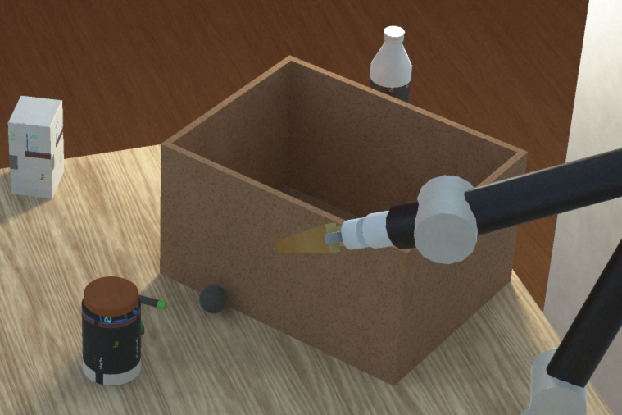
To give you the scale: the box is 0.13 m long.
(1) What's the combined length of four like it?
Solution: 0.52 m
